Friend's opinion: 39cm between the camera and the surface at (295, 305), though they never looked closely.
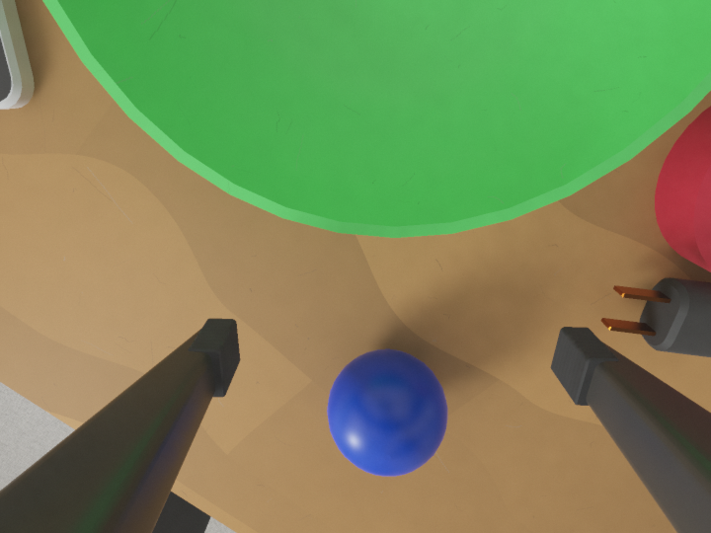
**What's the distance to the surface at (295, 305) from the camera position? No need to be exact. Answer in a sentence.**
The camera sees the surface at (295, 305) at a depth of 16cm.

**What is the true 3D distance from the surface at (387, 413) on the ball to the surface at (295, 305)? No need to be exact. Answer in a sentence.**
As the crow flies, the surface at (387, 413) on the ball to the surface at (295, 305) is 5cm.

